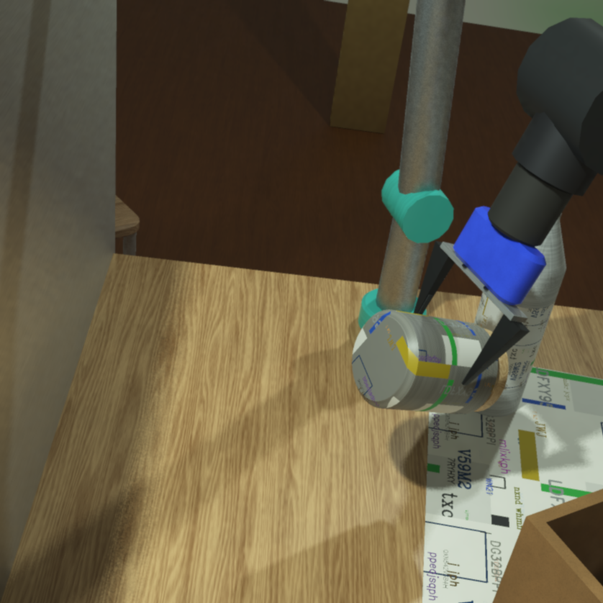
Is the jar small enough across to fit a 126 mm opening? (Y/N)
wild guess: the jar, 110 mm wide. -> Y
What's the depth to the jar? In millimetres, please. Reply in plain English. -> Its depth is about 794 mm.
